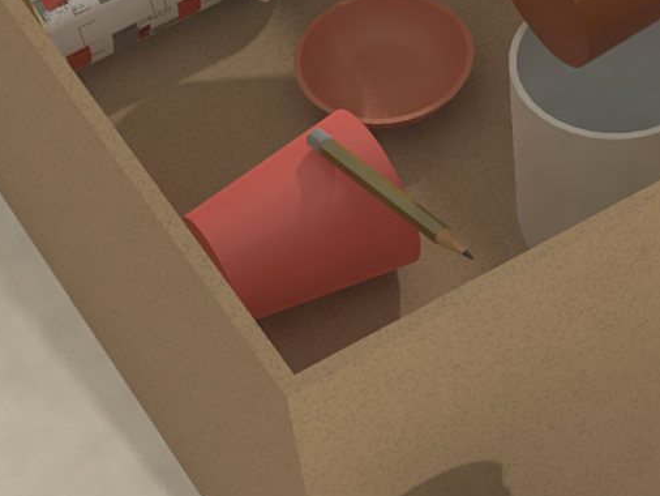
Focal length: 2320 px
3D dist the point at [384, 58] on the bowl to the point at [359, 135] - 12.9 cm
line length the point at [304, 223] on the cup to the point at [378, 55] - 16 cm
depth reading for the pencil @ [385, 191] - 93.7 cm
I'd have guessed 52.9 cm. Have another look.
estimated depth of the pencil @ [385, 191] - 93.7 cm
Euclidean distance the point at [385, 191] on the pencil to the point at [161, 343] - 12 cm
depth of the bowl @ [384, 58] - 109.7 cm
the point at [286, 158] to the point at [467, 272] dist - 10 cm
